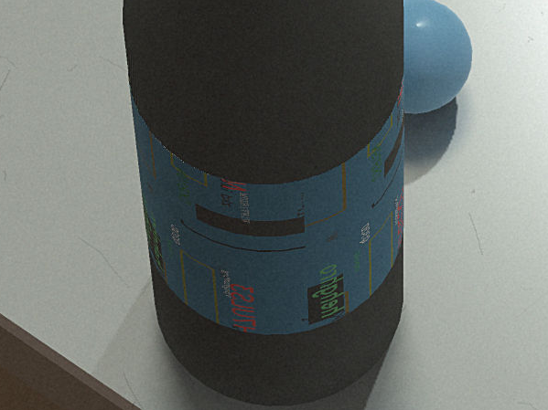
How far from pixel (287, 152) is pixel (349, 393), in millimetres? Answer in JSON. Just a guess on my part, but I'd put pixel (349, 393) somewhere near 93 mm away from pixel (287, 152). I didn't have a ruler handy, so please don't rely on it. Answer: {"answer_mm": 130}
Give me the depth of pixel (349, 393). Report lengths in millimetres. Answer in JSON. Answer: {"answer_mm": 1051}
